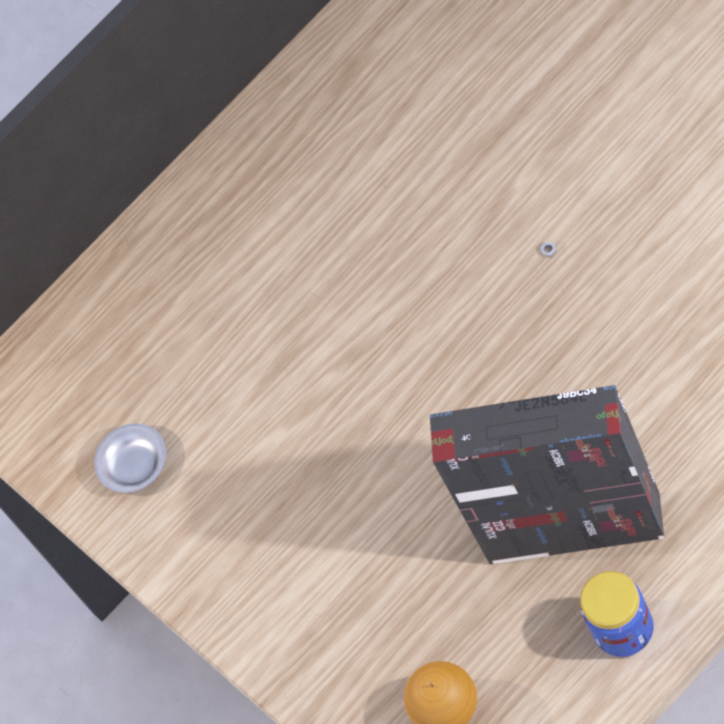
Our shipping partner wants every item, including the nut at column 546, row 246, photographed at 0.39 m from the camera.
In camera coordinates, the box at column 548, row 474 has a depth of 3.25 m.
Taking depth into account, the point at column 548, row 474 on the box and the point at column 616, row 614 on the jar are 0.17 m apart.
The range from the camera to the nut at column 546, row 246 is 3.6 m.
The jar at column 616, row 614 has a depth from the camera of 3.29 m.
